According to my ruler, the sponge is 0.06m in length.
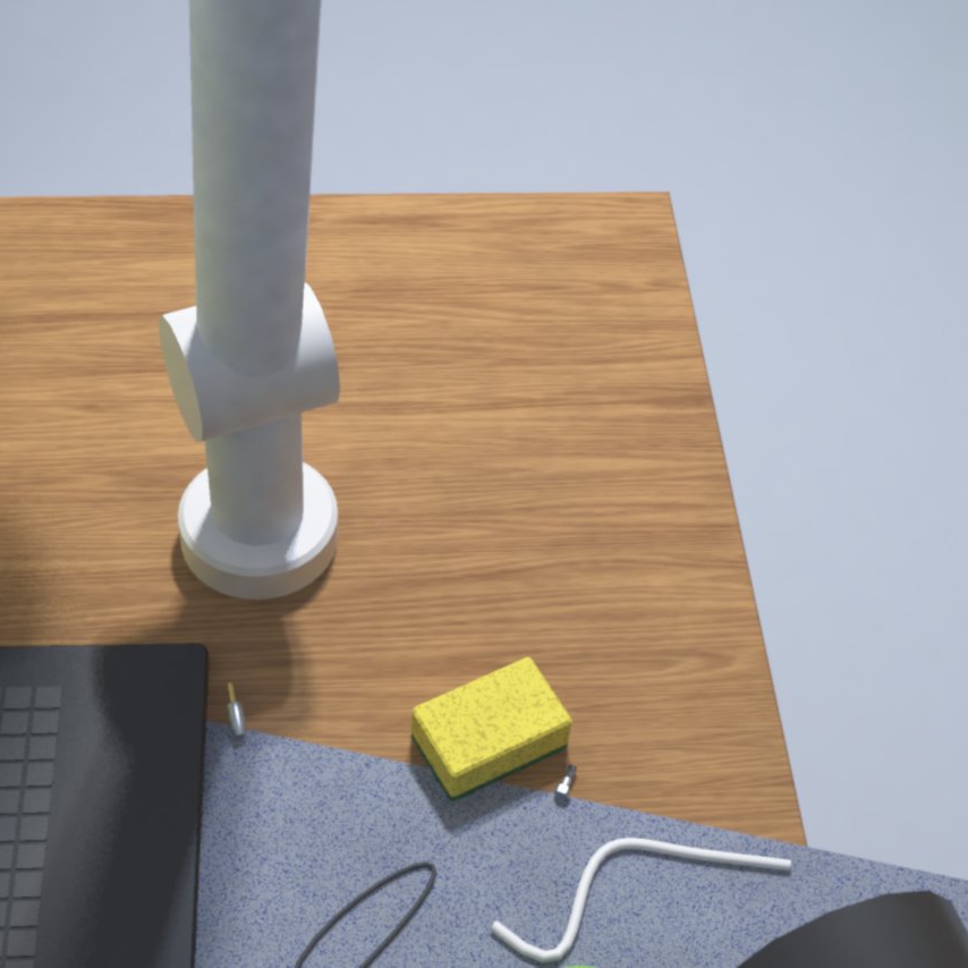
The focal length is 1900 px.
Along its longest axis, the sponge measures 0.06m.
